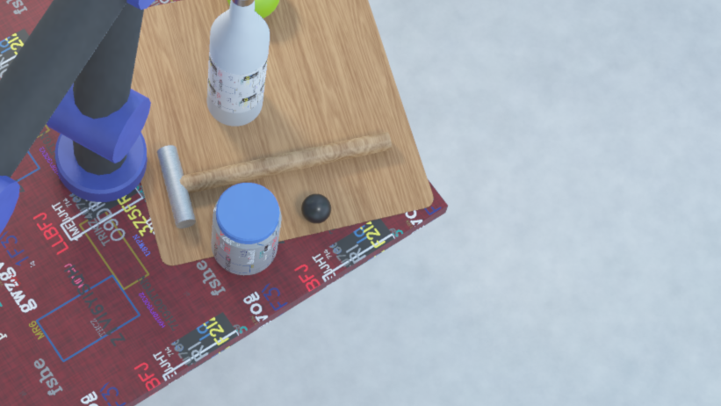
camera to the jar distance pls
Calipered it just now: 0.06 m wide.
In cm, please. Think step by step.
Real span = 6.0 cm (from the question)
Edges: (213, 226), (279, 231)
Apparent span = √((279 − 213)² + (231 − 226)²) = 66 px
Focal length ≈ 1870 px
Distance from the camera = focal length × real span / apparent span = 1870 × 6.0 / 66 = 170.0 cm
